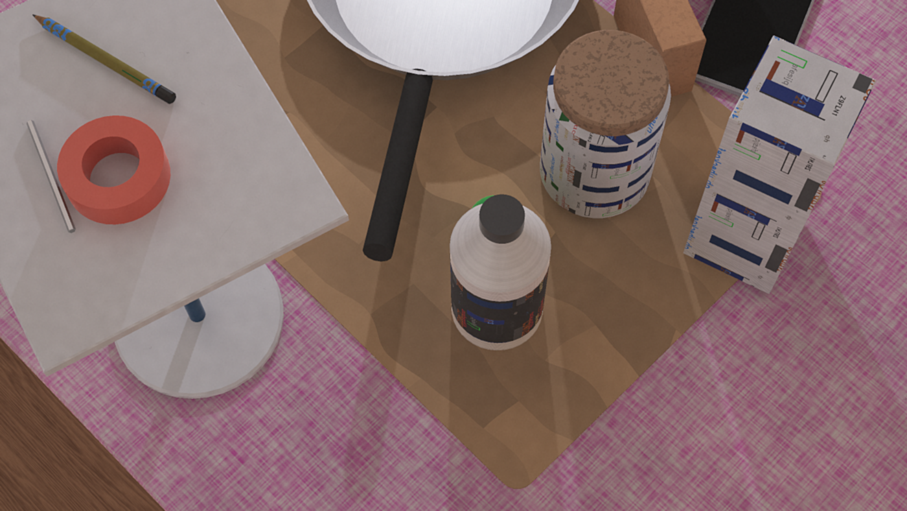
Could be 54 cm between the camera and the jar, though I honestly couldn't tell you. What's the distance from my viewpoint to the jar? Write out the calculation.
Actual size ≈ 8.4 cm
Edge pixels: (545, 115), (662, 132)
Size in the image = √((662 - 545)² + (132 - 115)²) = 118 px
Focal length ≈ 1380 px
Distance = focal length · actual size / size in the image = 1380 · 8.4 / 118 = 98.2 cm
